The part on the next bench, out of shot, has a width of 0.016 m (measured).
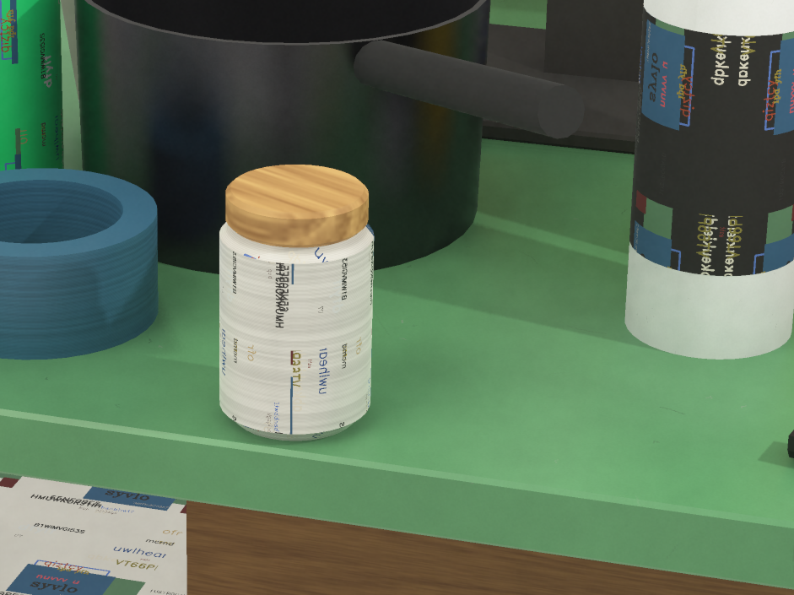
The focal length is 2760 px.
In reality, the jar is 0.06 m wide.
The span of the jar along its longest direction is 0.11 m.
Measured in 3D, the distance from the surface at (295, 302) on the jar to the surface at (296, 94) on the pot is 0.17 m.
